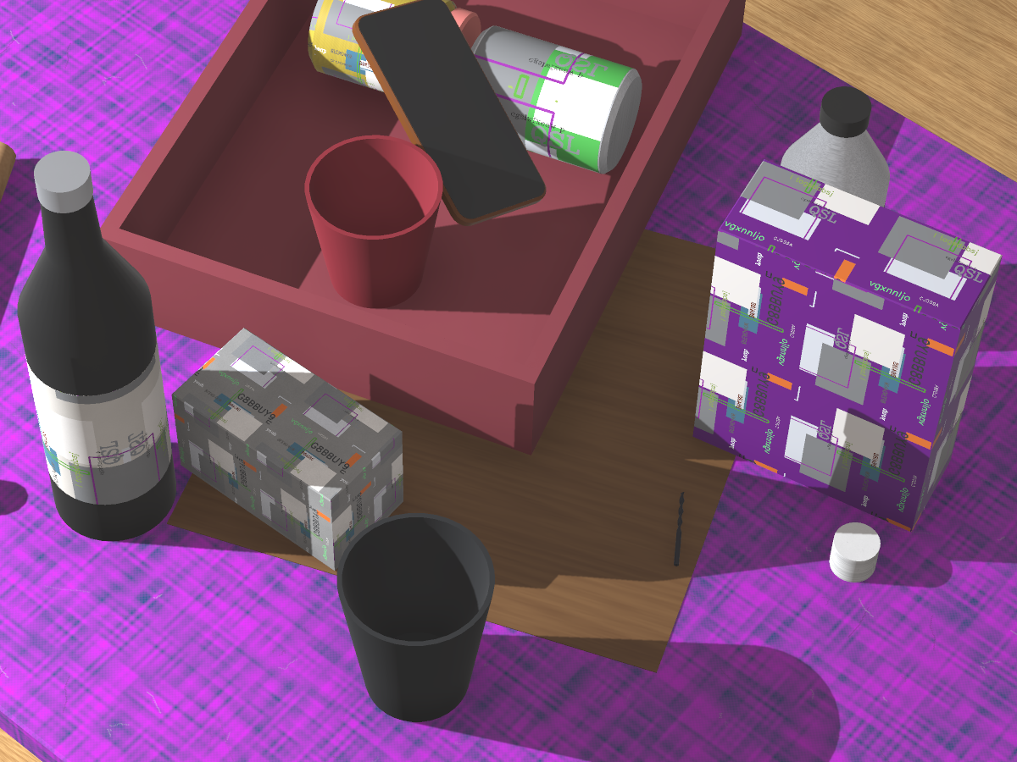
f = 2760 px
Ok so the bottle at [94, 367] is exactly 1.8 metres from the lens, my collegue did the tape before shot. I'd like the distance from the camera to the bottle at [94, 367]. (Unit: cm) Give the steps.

Distance from the camera ~ 180.0 cm (from the question)
Answer: 180.0 cm
